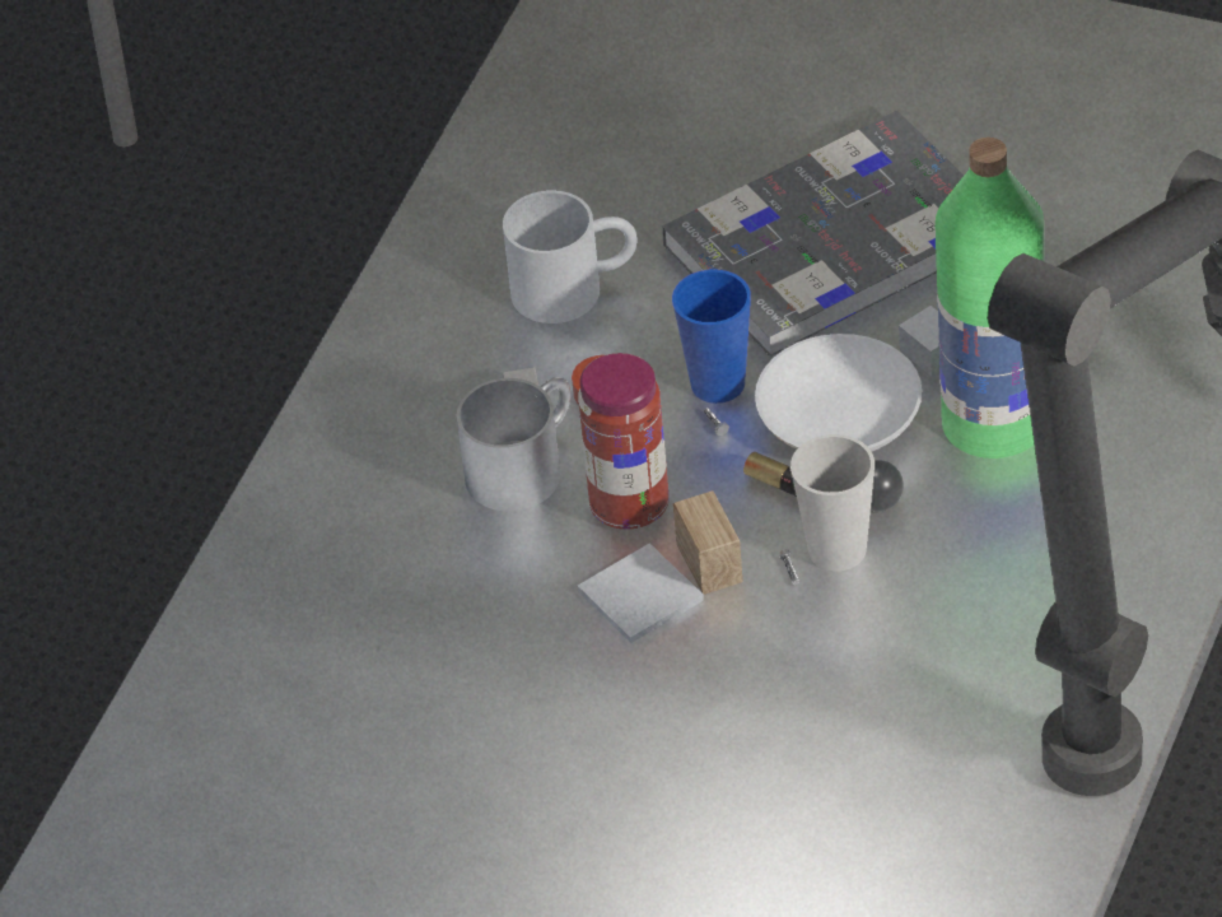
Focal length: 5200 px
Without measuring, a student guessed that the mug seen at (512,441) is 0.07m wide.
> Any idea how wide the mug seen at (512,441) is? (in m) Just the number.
0.08
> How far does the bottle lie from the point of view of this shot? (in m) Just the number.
4.21
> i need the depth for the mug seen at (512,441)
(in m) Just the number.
4.39
